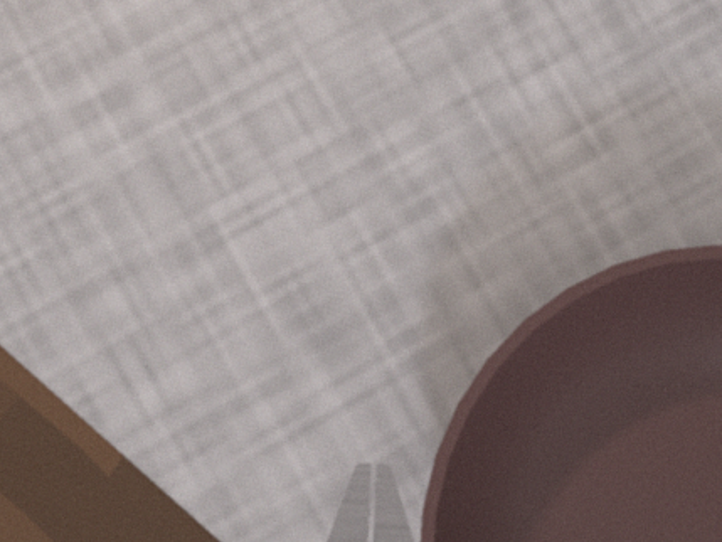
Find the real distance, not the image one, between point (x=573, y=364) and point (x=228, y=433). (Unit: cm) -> 9.2 centimetres.
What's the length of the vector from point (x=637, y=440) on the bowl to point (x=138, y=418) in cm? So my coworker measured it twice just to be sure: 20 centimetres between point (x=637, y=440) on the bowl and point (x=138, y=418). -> 20 centimetres.
